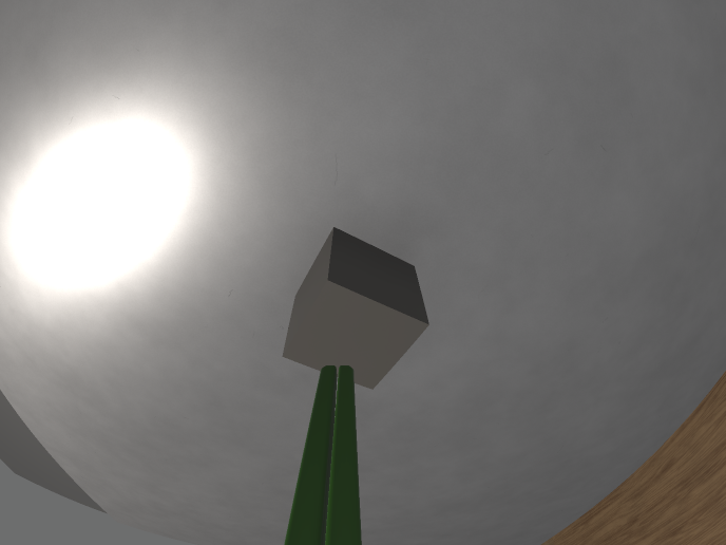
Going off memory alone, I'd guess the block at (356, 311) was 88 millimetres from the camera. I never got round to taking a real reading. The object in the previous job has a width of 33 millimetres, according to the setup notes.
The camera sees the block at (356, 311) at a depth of 152 millimetres.
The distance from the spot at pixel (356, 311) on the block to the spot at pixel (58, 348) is 273 millimetres.
